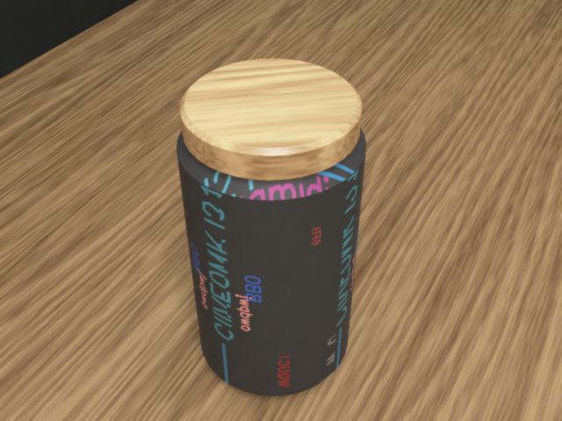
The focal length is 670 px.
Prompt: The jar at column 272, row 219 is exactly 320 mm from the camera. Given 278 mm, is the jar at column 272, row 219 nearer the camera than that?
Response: no

